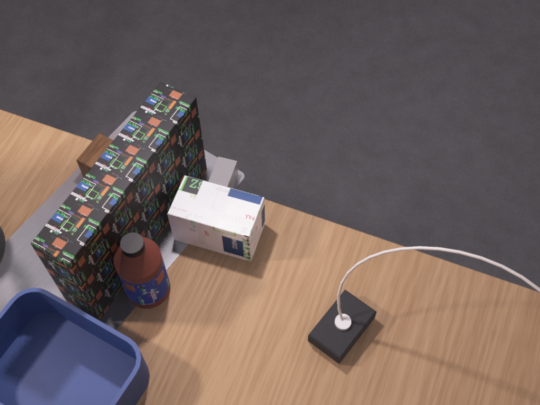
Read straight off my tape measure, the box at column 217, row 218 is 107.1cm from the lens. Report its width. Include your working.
Distance = 107.1 cm (your figure)
Edge pixels: (171, 204), (262, 230)
Size in pixels = sqrt((262 - 171)**2 + (230 - 204)**2) = 95 px
Focal length ~ 740 px
Actual size = distance * size in pixels / focal length = 107.1 * 95 / 740 = 13.7 cm
